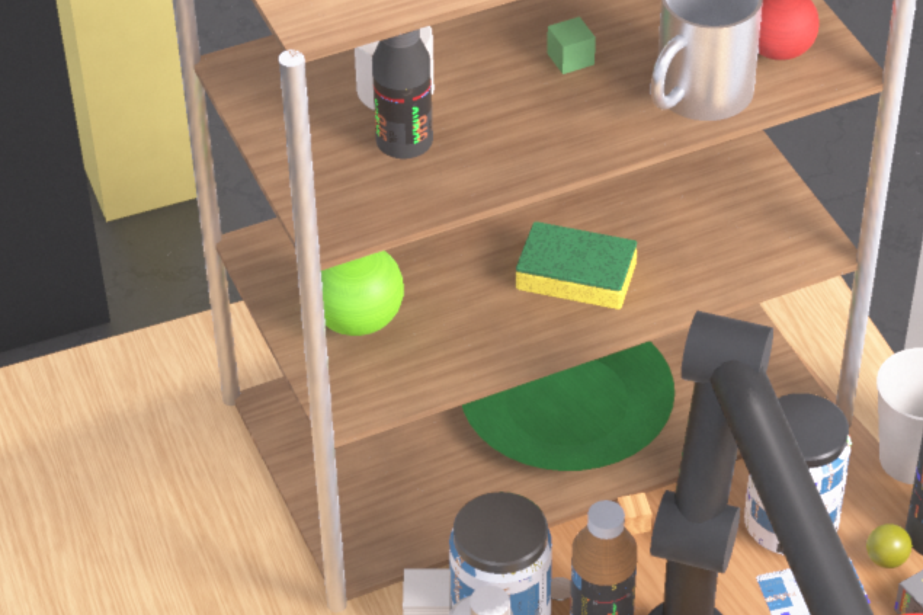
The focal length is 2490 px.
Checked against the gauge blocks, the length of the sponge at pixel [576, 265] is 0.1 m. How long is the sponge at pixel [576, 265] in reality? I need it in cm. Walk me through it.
Physical span: about 10.0 cm (given)
There's nothing to calculate: the length is 10.0 cm.
